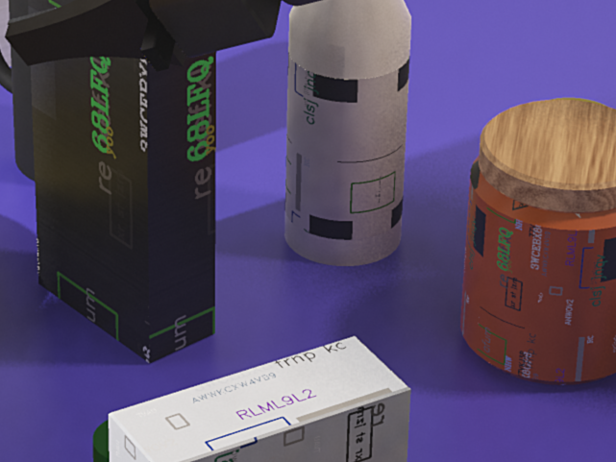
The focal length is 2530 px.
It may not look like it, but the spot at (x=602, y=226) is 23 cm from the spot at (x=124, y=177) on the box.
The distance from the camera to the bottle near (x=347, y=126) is 130.3 cm.
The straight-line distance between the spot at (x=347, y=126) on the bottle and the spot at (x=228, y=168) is 14.6 cm.
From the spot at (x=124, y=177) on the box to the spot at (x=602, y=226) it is 23 cm.
